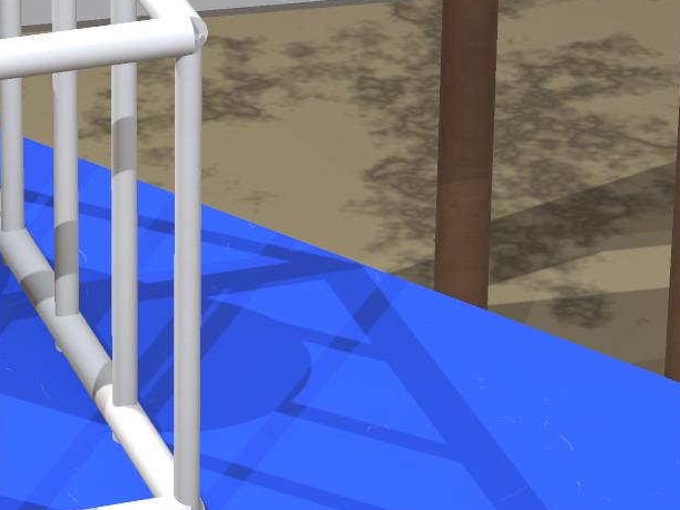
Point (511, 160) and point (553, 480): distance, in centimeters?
My estimate is 162.5 cm.

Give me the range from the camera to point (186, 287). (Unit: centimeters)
117.4 cm.

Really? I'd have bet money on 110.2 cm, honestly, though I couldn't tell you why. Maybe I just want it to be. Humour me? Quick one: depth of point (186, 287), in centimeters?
Point (186, 287) sits about 117.4 cm away.

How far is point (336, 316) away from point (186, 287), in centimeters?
Approximately 14 cm.

